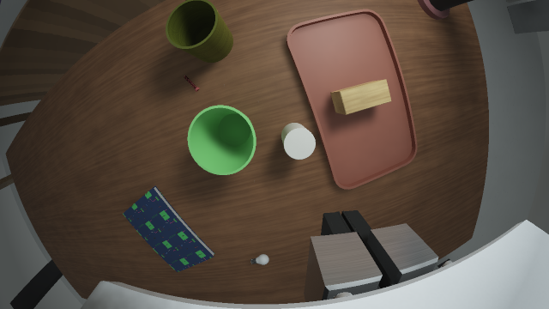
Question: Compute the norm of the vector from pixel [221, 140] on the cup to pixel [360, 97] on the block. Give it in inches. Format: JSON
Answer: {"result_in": 8.8}

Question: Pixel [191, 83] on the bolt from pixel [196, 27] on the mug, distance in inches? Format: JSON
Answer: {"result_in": 3.6}

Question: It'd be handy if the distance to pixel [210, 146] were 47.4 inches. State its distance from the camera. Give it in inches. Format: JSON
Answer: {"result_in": 11.2}

